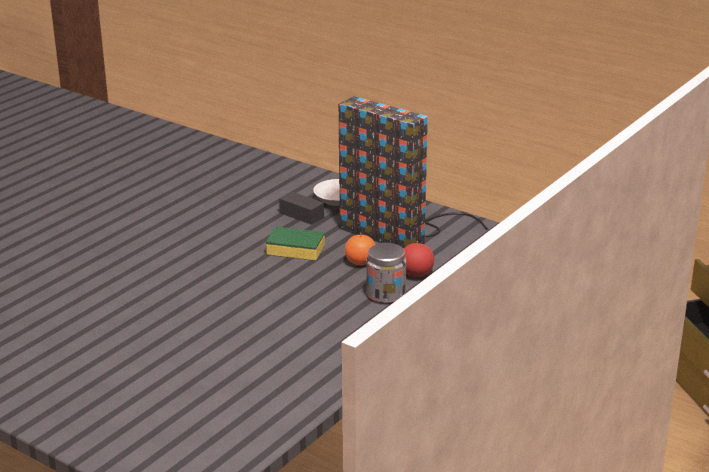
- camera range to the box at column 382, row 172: 2.58 meters
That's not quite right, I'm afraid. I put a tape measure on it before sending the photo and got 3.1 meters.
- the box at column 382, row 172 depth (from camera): 3.1 meters
